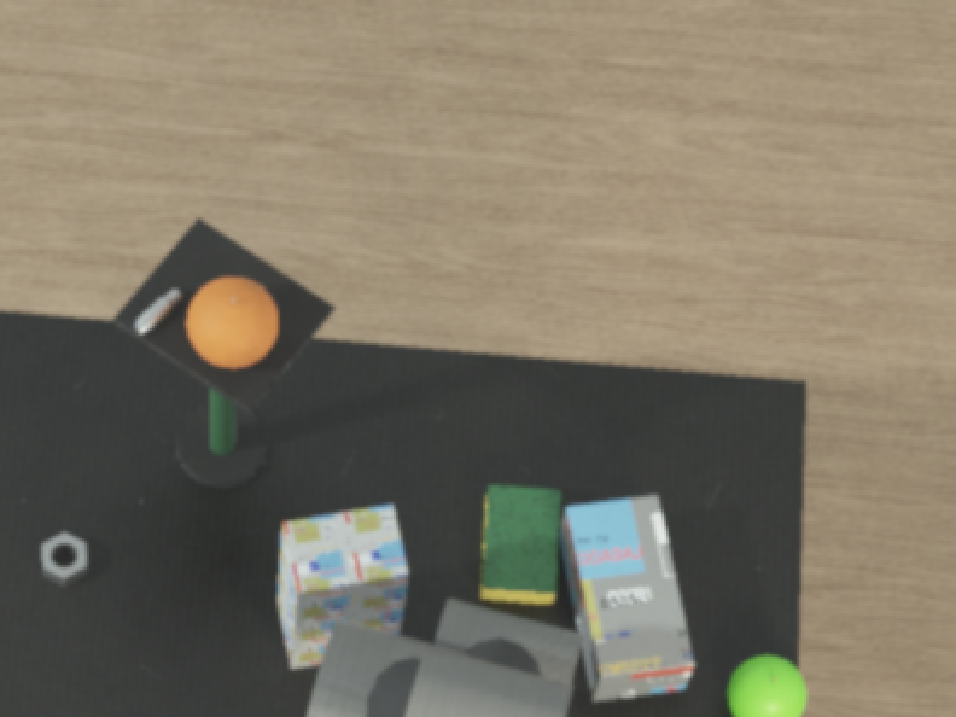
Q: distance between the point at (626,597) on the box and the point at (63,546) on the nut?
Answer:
0.5 meters
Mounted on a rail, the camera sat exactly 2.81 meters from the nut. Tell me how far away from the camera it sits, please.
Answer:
2.81 meters
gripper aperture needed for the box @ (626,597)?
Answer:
0.09 meters
